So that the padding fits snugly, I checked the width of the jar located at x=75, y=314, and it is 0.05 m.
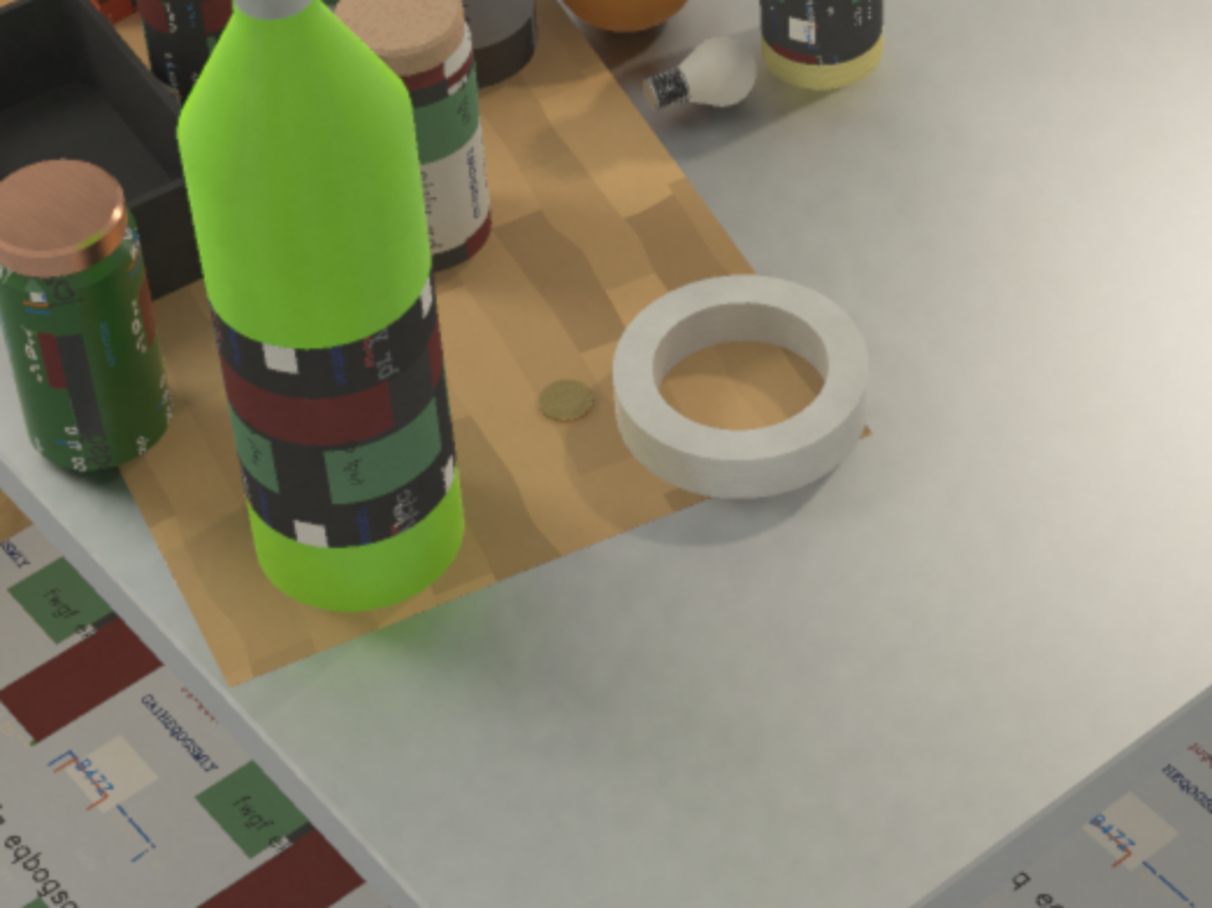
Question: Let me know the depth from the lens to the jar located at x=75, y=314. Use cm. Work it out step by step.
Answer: Actual span: about 5.0 cm (from the question)
Edge pixels: (2, 332), (149, 296)
Span in the image = sqrt((149 - 2)^2 + (332 - 296)^2) = 151 px
Focal length: about 3530 px
Depth = focal length * actual span / span in the image = 3530 * 5.0 / 151 = 116.9 cm
